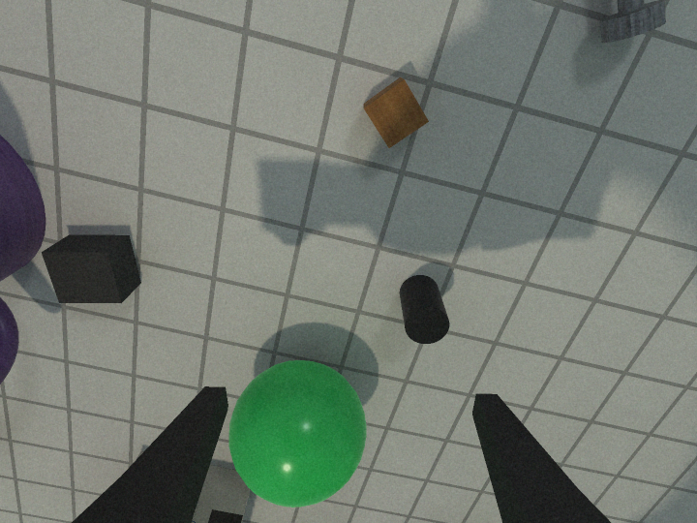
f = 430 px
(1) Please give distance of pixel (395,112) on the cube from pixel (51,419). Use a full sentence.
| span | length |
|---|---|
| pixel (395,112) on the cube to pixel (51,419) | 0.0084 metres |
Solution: About 0.268 metres, going by the photo. Is 0.0084 metres a typo?
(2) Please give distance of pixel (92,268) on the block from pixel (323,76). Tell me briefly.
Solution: roughly 0.131 metres
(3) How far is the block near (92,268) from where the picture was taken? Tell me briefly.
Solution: 0.191 metres from the camera.
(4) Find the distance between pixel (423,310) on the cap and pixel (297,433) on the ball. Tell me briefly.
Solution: The distance is about 0.074 metres.
